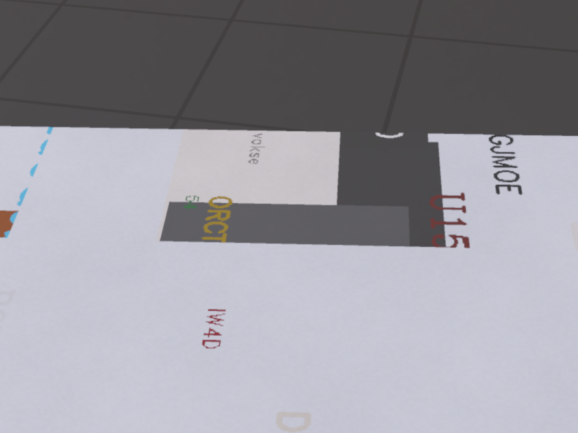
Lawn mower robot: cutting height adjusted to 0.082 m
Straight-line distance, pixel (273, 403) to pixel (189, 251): 0.044 m.
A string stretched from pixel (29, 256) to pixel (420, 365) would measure 0.08 m.
